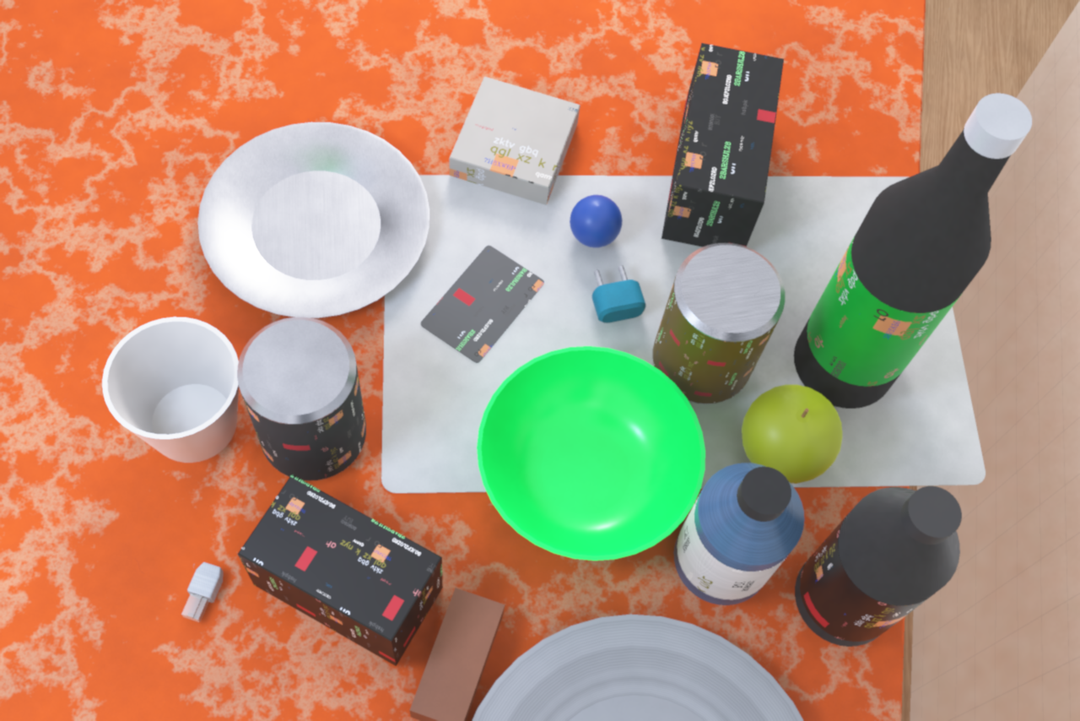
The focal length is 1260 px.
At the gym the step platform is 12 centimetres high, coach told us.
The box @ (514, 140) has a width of 8.2 centimetres.
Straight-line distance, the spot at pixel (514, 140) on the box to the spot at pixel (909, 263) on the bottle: 34.7 centimetres.
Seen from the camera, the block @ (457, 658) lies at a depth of 80 centimetres.
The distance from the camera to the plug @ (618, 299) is 92.1 centimetres.
